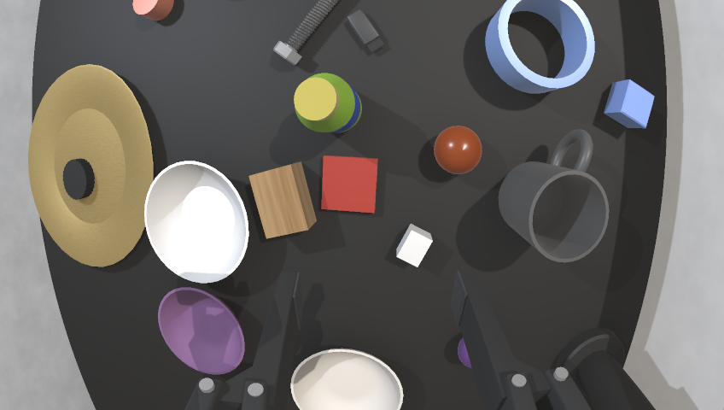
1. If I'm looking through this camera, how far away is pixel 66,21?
It's 0.343 m away.
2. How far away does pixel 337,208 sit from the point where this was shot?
Around 0.345 m.
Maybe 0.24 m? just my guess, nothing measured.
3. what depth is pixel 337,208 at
About 0.345 m from the camera.
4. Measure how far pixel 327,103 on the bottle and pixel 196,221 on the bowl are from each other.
Somewhere around 0.217 m.
